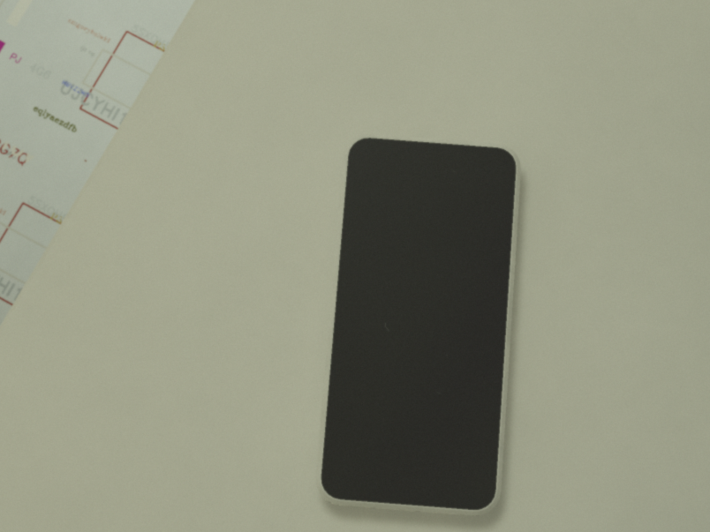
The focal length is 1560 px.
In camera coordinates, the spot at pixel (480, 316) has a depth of 60 centimetres.
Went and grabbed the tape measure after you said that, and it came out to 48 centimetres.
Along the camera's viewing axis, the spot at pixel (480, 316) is 48 centimetres out.
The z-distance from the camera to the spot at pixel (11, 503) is 48 centimetres.
